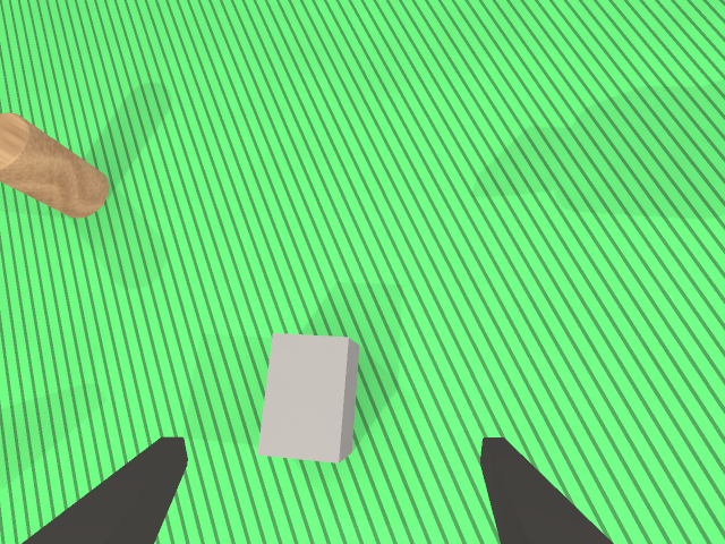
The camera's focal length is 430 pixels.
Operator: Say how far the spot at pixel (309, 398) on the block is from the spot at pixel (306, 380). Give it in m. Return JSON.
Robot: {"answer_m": 0.009}
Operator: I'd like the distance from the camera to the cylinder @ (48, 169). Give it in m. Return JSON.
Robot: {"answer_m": 0.265}
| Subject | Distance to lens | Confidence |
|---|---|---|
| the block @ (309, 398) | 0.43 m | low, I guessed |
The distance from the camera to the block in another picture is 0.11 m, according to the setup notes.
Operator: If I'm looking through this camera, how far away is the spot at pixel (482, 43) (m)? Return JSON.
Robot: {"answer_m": 0.306}
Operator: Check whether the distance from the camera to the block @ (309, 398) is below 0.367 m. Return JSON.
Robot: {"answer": true}
